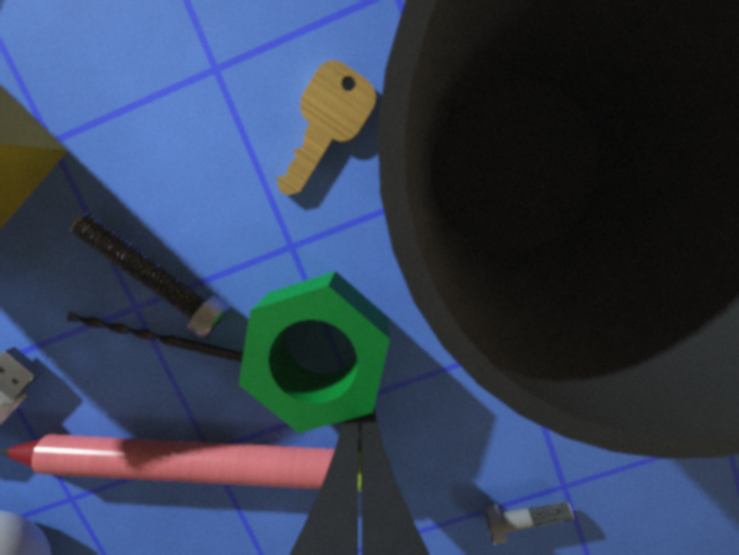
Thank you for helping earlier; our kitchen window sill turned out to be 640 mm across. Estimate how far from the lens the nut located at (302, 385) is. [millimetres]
About 133 mm

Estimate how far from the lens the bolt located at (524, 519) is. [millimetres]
About 145 mm

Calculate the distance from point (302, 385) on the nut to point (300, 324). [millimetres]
About 19 mm

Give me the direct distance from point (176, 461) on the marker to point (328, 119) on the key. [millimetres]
About 115 mm

